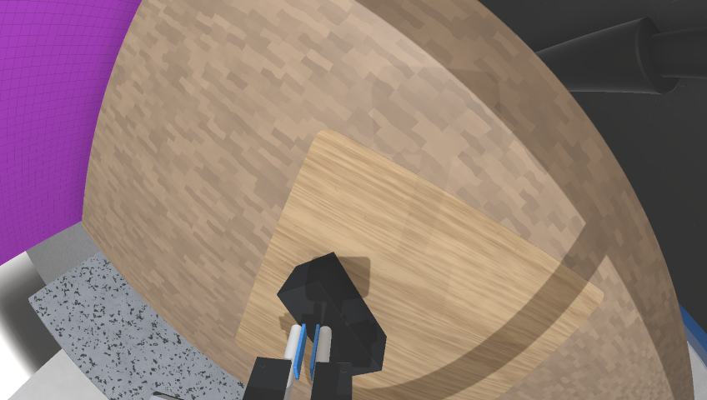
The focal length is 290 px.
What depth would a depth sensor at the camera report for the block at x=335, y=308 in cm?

approx. 28 cm

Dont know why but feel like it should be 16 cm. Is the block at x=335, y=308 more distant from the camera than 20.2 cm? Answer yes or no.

yes

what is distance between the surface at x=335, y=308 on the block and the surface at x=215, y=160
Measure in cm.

approx. 22 cm

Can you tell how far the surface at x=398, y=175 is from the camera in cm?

approx. 28.9 cm

